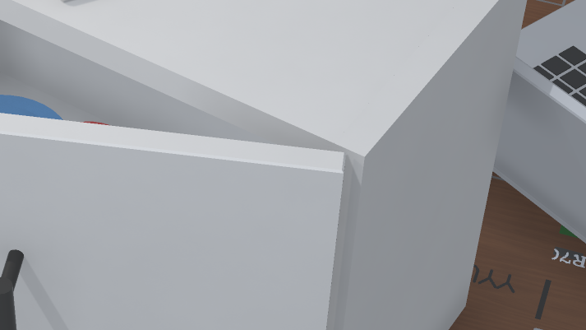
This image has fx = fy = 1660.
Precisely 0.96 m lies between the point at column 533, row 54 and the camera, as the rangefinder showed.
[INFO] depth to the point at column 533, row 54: 0.96 m
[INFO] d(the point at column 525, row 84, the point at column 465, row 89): 0.07 m
